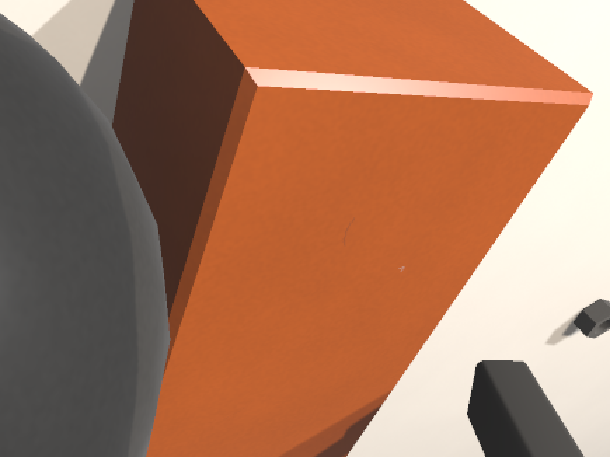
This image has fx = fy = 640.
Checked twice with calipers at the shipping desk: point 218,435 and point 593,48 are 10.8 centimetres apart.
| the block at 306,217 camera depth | 7.5 centimetres |
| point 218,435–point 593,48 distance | 10.8 centimetres |
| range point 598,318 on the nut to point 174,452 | 18.4 centimetres |
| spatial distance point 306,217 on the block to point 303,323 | 2.2 centimetres |
